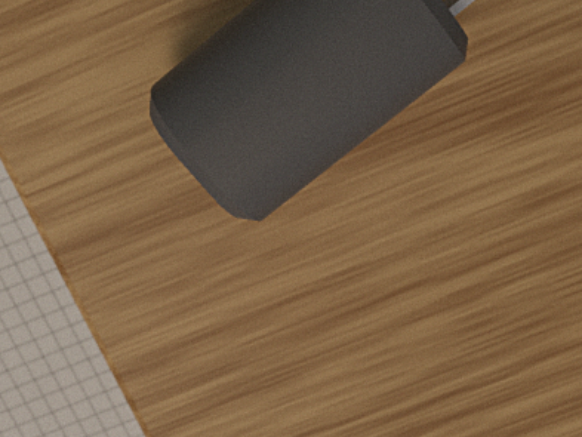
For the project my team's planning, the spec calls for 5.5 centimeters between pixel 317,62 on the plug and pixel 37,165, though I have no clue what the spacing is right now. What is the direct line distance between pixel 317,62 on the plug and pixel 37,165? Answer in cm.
It comes to 5.6 centimeters.

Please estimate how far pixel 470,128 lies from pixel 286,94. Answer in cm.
Straight line: 4.1 centimeters.

